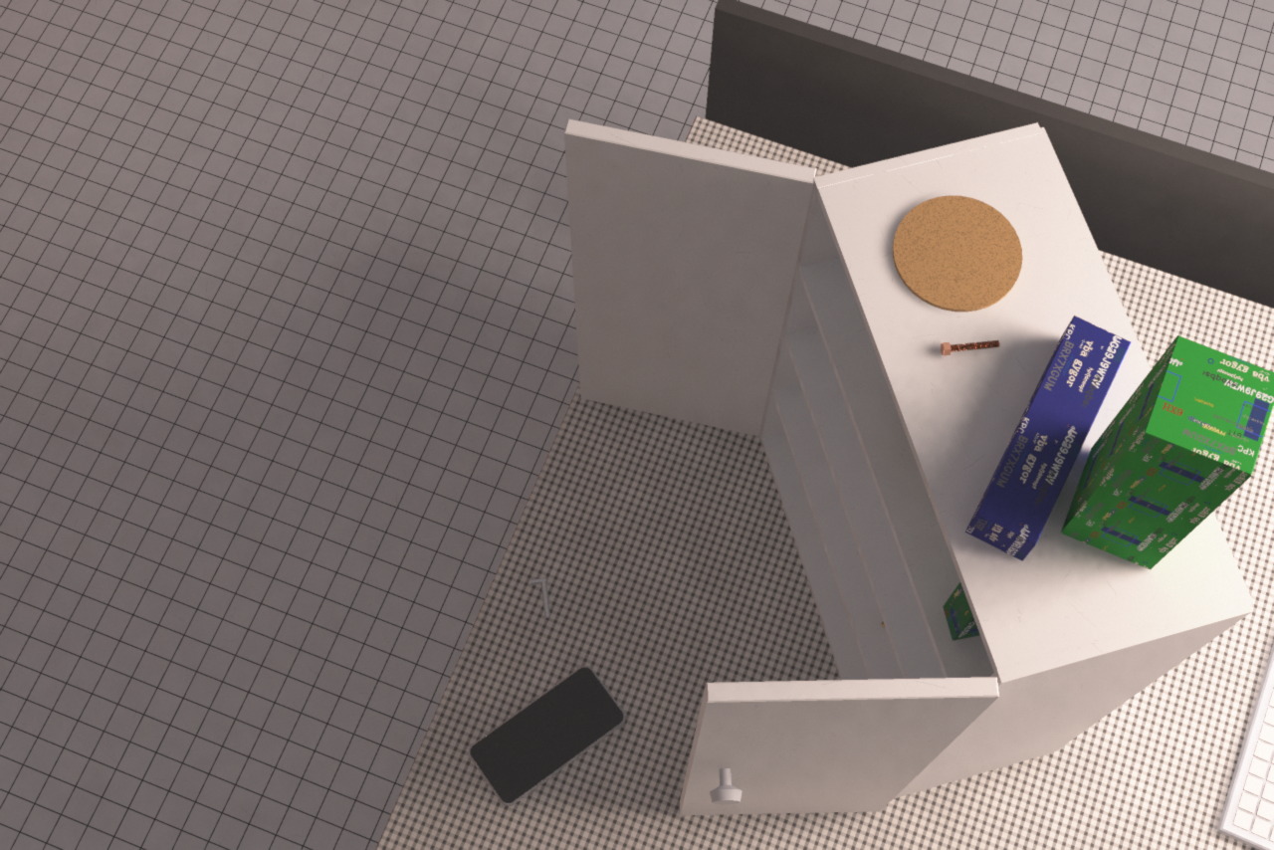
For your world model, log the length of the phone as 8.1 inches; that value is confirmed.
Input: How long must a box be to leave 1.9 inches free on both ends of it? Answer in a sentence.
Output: That comes to 11.9 inches.
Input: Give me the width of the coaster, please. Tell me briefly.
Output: 5.2 inches
